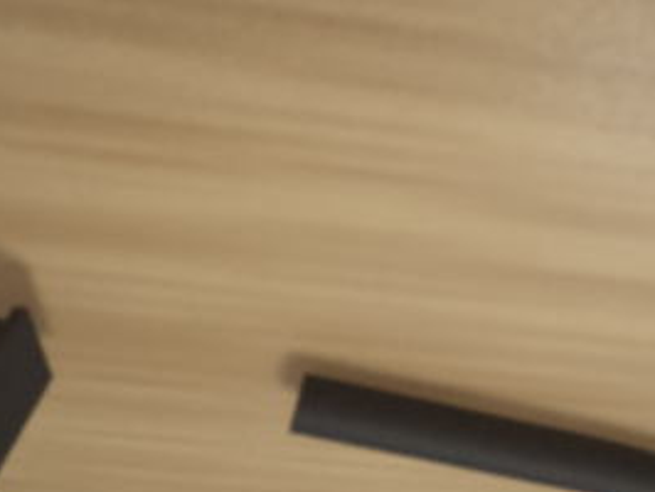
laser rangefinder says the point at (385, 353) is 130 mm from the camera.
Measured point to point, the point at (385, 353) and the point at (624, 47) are 62 mm apart.
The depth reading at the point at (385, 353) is 130 mm.
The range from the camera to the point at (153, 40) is 101 mm.
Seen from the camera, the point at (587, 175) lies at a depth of 103 mm.
